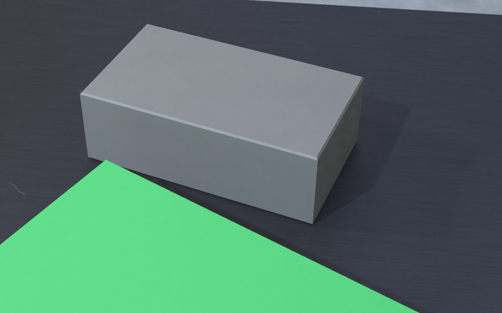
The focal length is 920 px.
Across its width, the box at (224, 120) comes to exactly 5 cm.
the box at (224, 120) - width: 5 cm
